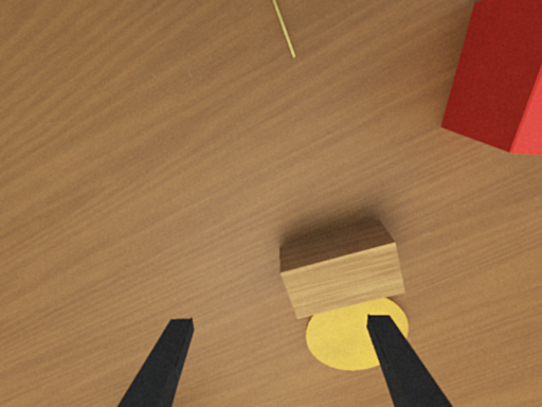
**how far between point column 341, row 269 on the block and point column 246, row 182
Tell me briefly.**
Straight line: 93 millimeters.

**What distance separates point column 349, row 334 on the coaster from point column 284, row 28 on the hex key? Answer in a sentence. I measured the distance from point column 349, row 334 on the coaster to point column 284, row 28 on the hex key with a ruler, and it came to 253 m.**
I think there's been a mix-up: it looks like 253 millimeters, not 253 m.

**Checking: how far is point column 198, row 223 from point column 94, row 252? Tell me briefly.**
Roughly 92 millimeters in a straight line.

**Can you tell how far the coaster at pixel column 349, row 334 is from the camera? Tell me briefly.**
Roughly 289 millimeters.

